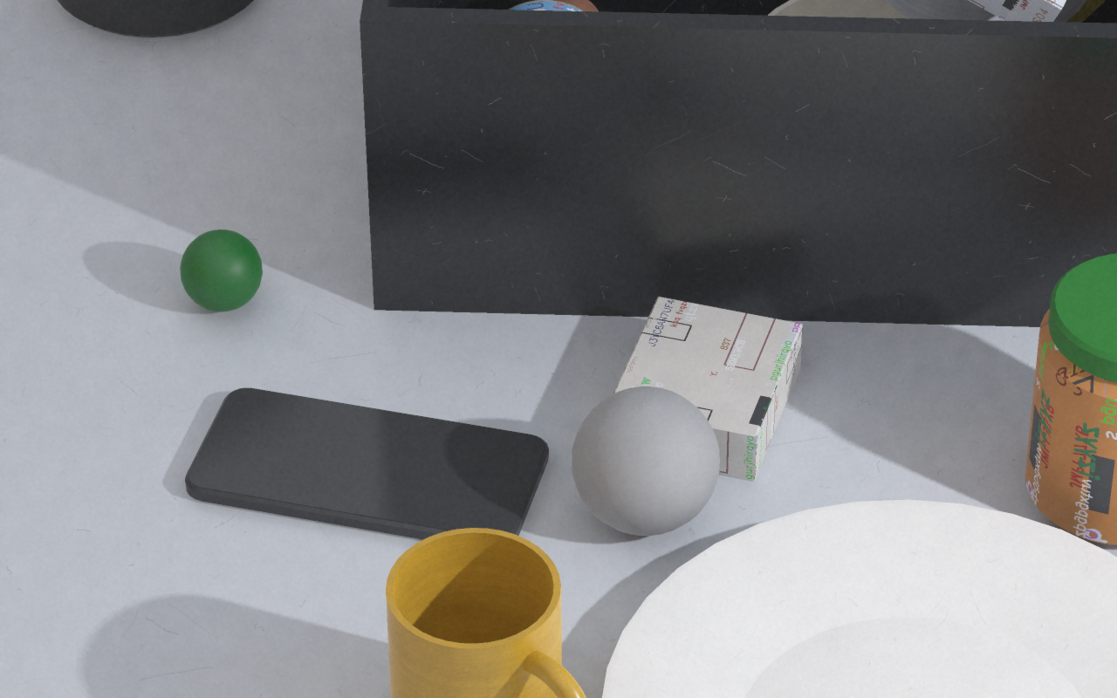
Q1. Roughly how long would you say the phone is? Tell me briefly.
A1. It comes to about 16 centimeters.

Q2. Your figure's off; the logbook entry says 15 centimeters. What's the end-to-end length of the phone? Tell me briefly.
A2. It's 15 centimeters long.

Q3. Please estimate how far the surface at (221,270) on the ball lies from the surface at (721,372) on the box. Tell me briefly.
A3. It comes to 24 centimeters.

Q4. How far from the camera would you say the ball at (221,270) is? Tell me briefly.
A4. It's 168 centimeters away.

